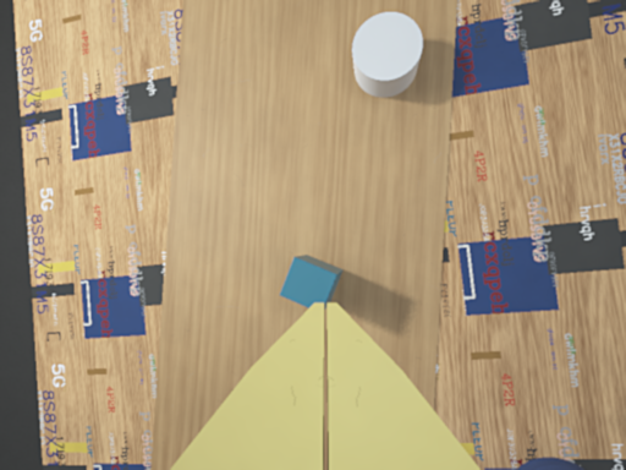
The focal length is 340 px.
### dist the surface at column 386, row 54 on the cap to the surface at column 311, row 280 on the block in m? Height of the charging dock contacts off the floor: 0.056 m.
roughly 0.169 m

